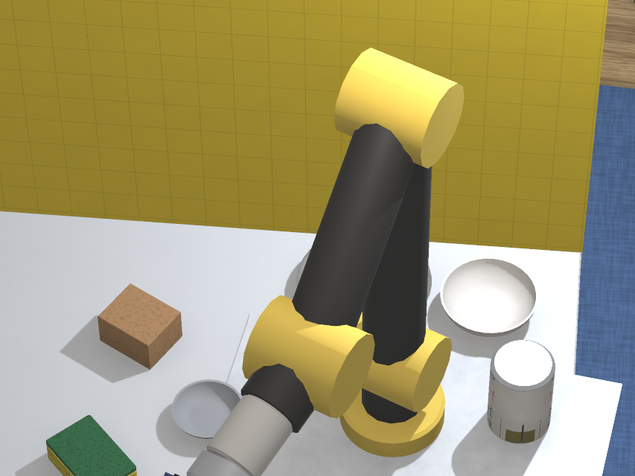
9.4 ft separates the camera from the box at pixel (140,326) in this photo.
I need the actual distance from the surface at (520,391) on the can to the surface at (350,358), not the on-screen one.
1.2 ft.
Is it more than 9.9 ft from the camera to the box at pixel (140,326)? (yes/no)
No.
